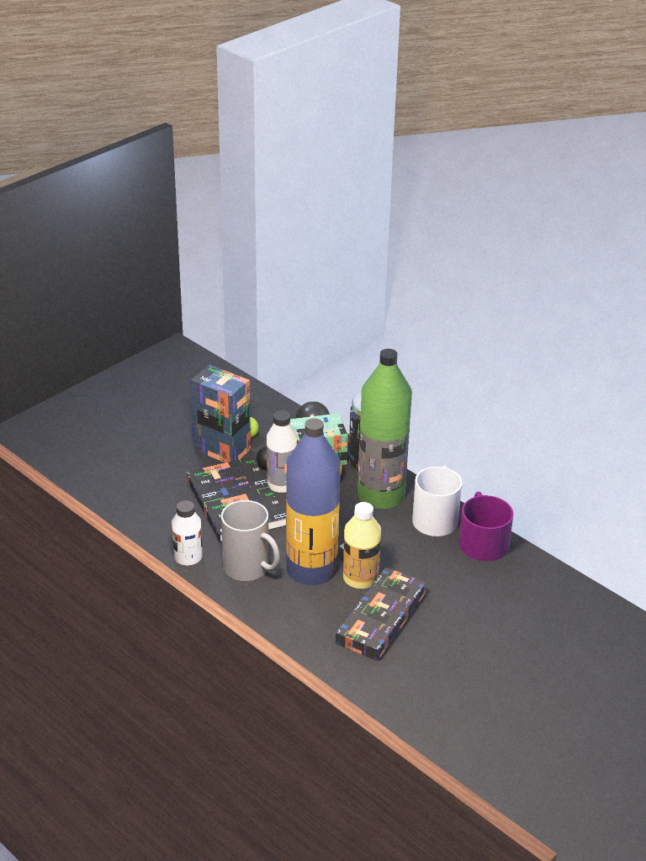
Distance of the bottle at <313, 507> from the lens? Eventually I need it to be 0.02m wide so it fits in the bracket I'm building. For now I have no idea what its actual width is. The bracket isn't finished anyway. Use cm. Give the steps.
Physical span: about 8.6 cm
Opposite edges: (287, 501), (339, 501)
Apparent span = 339 - 287 = 52 px
Focal length: about 1430 px
Distance = focal length * physical span / apparent span = 1430 * 8.6 / 52 = 236.5 cm
